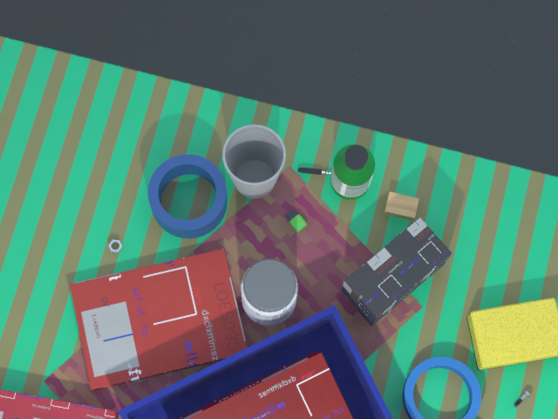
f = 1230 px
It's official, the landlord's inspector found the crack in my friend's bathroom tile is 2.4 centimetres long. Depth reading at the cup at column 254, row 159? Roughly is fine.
Roughly 167 centimetres.

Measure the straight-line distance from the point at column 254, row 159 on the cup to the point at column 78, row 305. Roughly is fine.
It comes to 31 centimetres.

